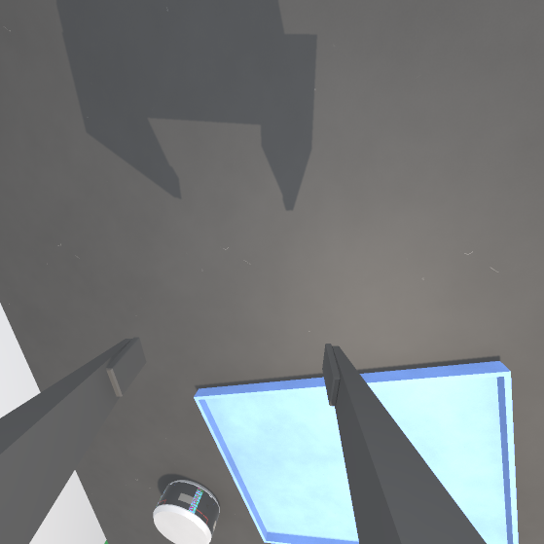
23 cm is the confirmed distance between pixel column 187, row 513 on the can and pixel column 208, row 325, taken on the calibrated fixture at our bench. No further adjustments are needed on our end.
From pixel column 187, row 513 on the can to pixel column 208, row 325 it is 23 cm.
